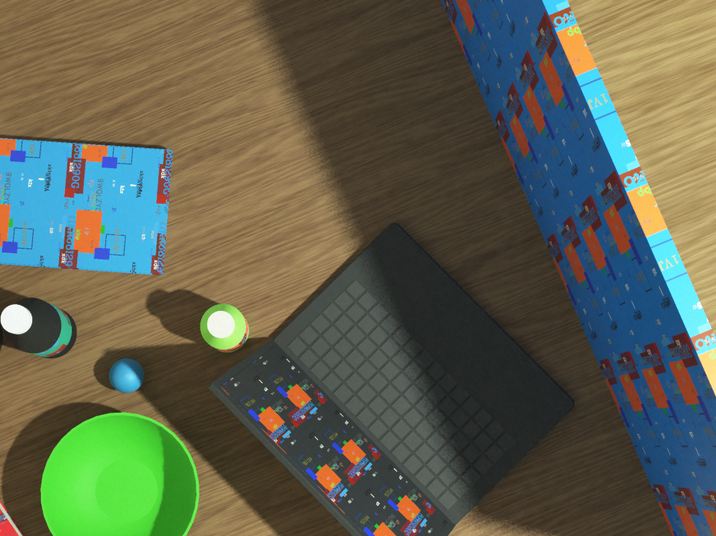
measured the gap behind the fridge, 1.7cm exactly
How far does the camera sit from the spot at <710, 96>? around 306cm
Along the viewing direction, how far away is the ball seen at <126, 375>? around 204cm
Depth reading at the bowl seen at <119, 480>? around 206cm
